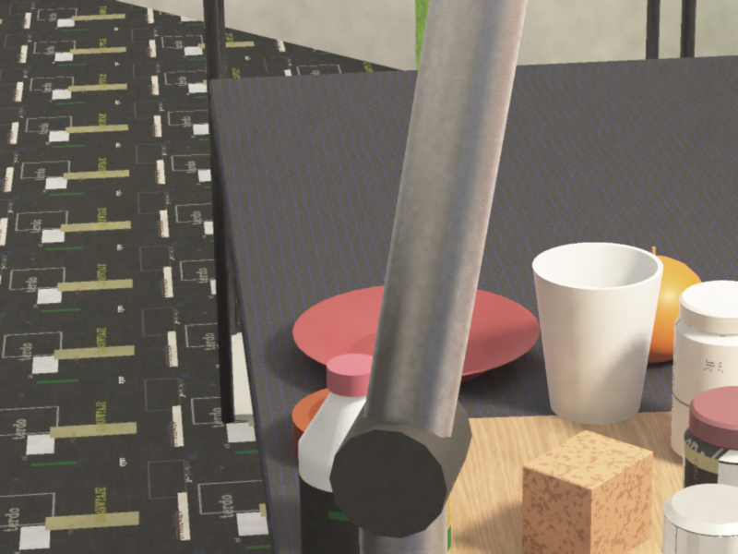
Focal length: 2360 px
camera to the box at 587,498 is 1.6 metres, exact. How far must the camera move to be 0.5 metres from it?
1.1 metres.
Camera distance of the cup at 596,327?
Approximately 1.808 metres.
